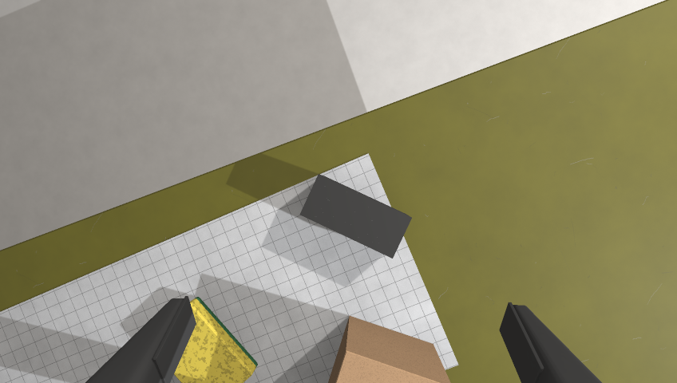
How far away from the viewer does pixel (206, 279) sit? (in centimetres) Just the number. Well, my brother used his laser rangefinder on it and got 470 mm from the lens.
47
